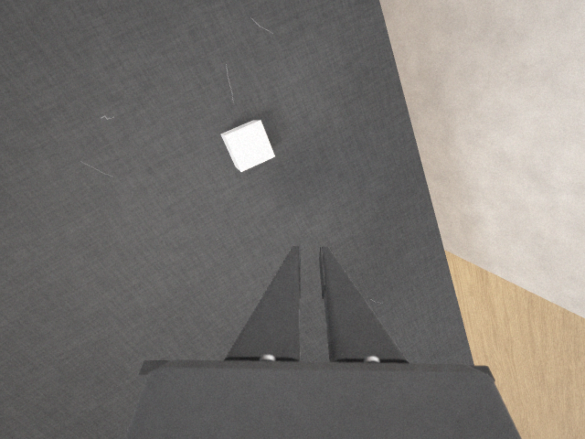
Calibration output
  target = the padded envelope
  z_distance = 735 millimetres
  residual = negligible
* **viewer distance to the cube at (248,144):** 233 millimetres
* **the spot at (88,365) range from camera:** 272 millimetres
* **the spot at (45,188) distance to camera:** 224 millimetres
